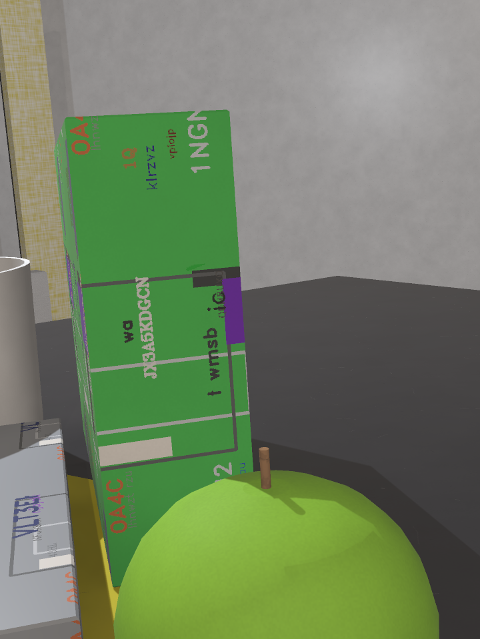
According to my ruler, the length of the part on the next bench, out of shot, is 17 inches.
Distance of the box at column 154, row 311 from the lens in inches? 11.4
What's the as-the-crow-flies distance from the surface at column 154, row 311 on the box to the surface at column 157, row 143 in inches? 2.4
